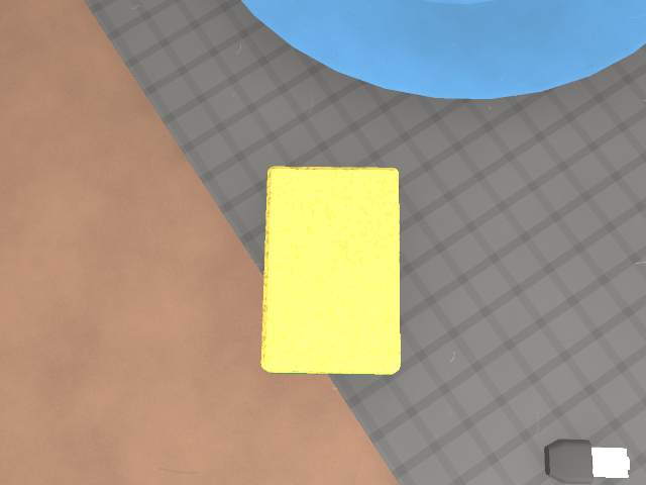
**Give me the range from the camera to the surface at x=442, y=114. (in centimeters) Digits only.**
35.5

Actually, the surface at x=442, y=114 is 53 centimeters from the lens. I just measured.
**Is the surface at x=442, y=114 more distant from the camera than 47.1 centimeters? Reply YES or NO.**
YES

